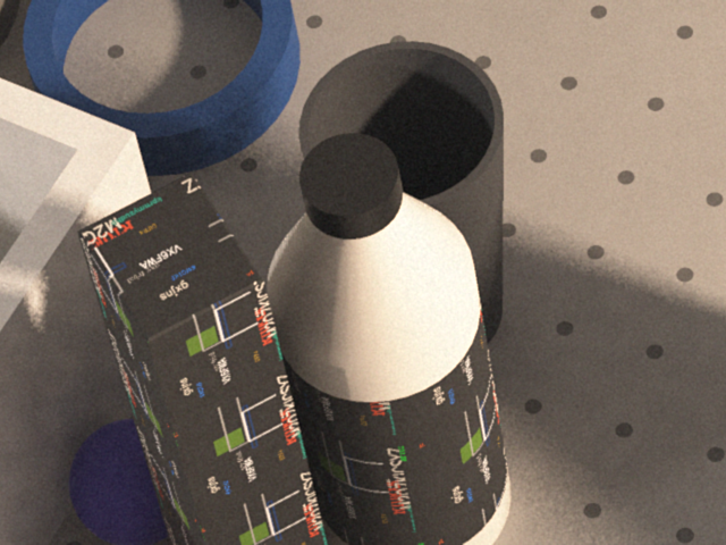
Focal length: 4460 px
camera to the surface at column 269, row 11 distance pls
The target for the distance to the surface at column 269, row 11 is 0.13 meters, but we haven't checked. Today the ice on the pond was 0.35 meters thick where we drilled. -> Approx. 1.59 meters.
